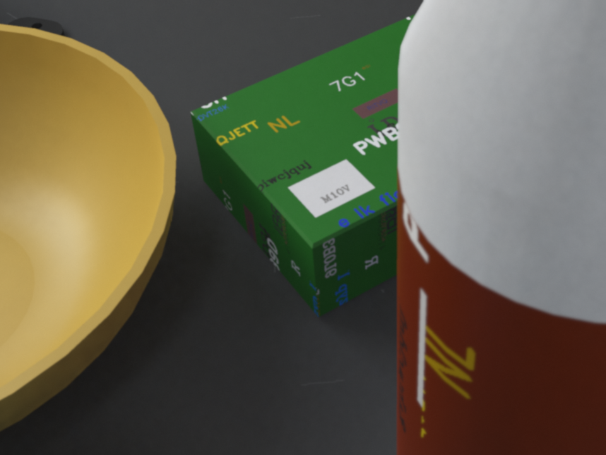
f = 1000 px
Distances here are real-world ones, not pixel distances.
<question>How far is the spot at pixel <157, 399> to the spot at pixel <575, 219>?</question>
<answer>~164 millimetres</answer>
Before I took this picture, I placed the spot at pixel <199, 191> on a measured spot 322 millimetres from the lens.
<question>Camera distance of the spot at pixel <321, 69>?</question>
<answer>~312 millimetres</answer>
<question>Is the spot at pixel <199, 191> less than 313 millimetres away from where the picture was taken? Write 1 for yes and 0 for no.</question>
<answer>0</answer>
